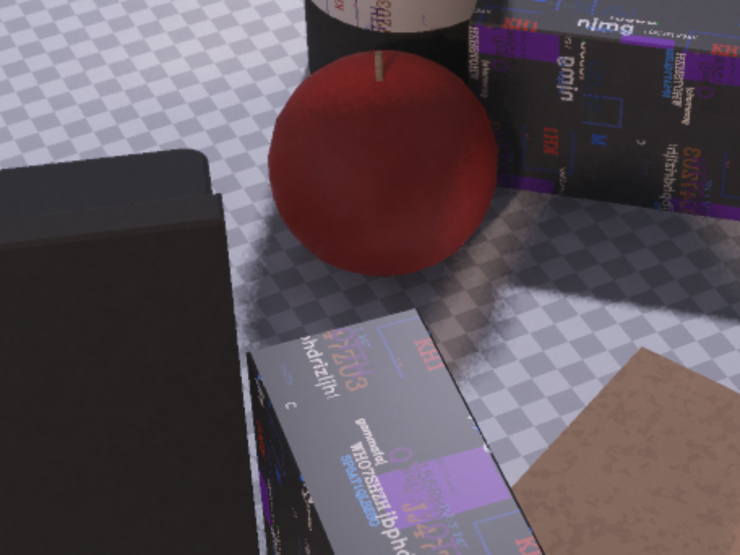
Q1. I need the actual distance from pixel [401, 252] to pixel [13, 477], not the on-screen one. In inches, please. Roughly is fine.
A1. 8 inches

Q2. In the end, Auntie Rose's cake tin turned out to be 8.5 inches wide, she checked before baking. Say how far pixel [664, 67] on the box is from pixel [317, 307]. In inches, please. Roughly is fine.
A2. 5 inches

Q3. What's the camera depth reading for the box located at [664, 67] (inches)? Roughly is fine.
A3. 26 inches

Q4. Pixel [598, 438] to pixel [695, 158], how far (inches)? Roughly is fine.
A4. 5 inches

